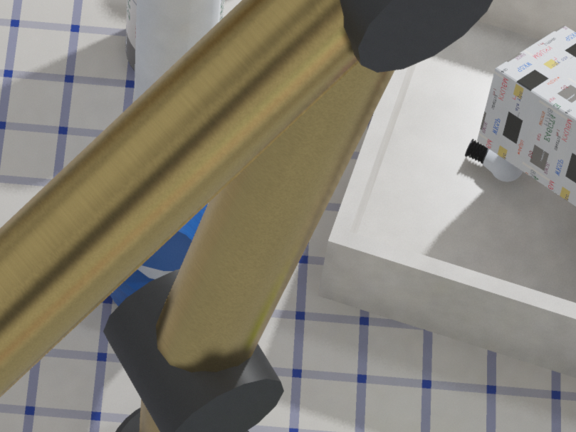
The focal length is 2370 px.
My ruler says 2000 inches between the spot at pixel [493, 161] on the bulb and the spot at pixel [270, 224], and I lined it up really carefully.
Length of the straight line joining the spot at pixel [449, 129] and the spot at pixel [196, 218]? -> 10.1 inches
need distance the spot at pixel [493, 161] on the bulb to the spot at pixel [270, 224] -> About 17.6 inches, going by the photo. Is 2000 inches a typo?
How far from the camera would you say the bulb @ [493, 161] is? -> 63.4 inches
